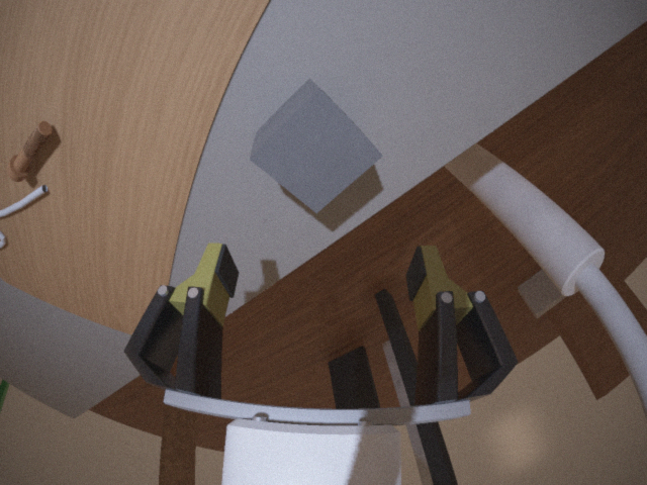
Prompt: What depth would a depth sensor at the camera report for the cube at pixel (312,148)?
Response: 118 millimeters

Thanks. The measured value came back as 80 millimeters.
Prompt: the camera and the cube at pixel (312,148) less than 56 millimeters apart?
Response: no

